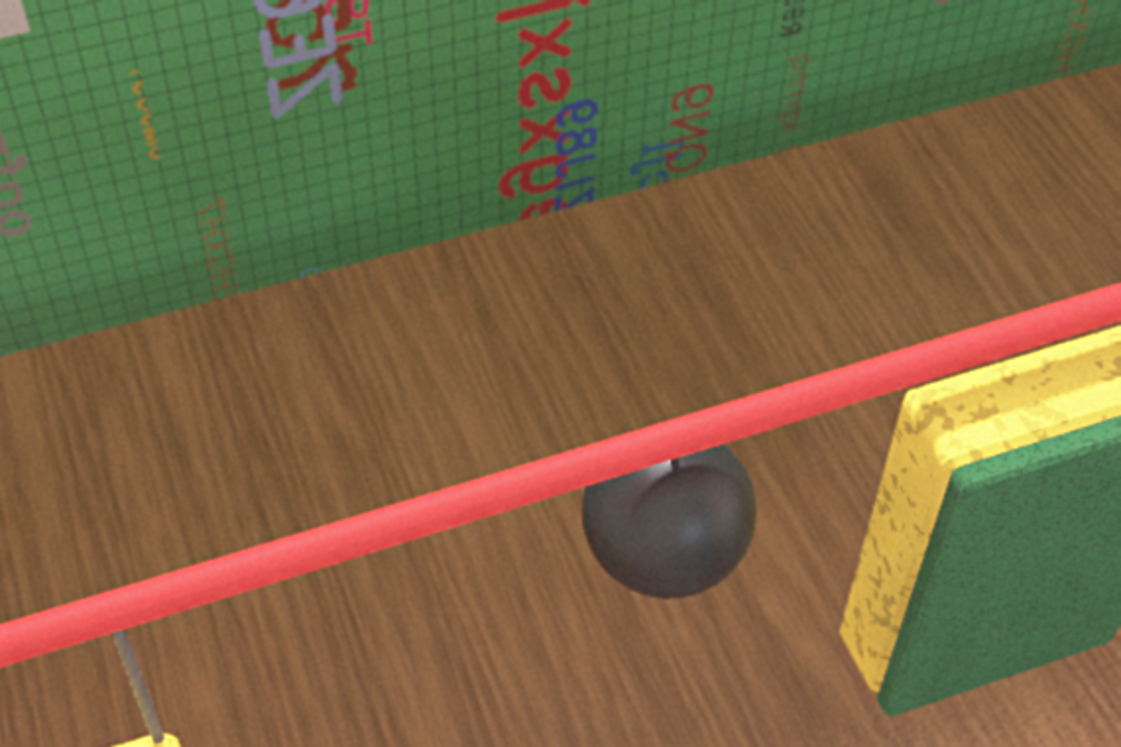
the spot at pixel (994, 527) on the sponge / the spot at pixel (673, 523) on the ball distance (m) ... 0.07
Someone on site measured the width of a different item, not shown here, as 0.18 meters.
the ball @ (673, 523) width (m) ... 0.03
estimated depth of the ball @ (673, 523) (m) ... 0.33
